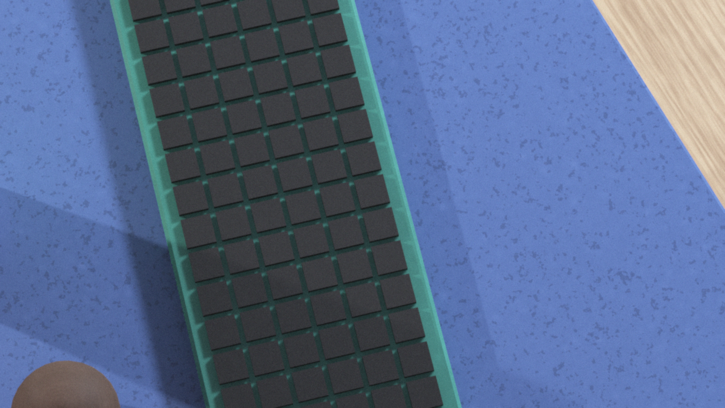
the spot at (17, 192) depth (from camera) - 146 centimeters
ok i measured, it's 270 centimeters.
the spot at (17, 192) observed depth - 270 centimeters
